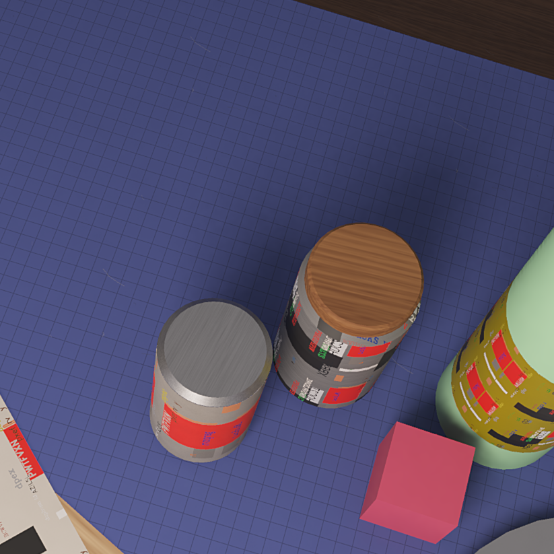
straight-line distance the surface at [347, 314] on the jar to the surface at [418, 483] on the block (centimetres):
13
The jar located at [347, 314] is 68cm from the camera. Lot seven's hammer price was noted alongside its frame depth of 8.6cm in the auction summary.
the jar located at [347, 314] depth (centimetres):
68
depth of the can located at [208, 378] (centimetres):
67
